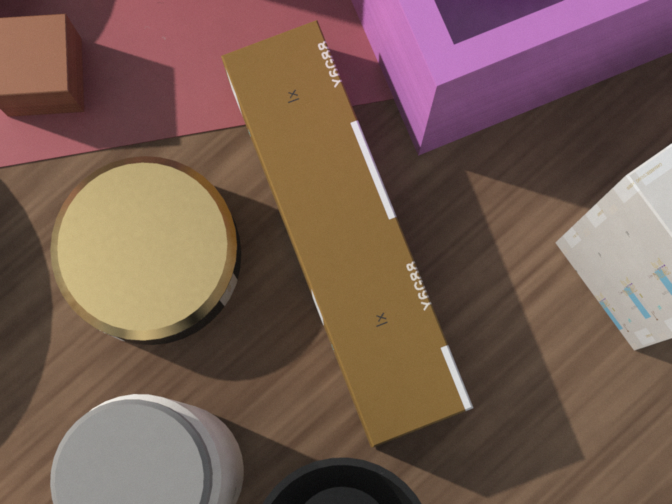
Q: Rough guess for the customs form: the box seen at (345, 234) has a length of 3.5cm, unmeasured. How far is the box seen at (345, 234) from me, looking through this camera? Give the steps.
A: Real size ≈ 19.0 cm
Endpoints: (268, 38), (422, 428)
Apparent size = √((422 - 268)² + (428 - 38)²) = 419 px
Focal length ≈ 1270 px
Depth = focal length × real size / apparent size = 1270 × 19.0 / 419 = 57.6 cm
